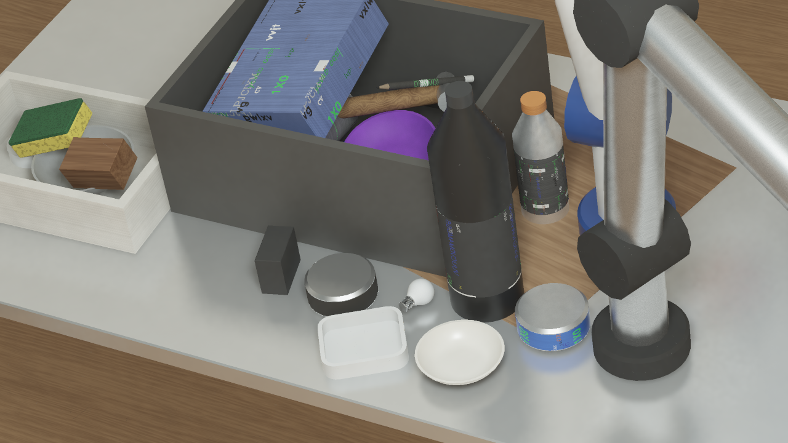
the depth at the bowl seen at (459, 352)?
2.64 m
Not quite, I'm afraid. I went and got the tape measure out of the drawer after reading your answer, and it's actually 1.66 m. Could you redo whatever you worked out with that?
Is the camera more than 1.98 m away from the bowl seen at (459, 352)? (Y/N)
N
